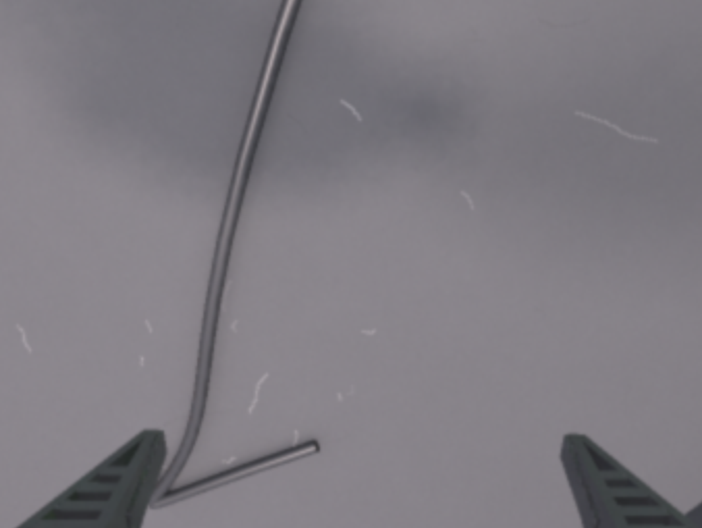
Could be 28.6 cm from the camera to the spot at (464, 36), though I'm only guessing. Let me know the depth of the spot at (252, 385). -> about 26.6 cm
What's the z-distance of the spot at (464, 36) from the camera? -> about 20.2 cm
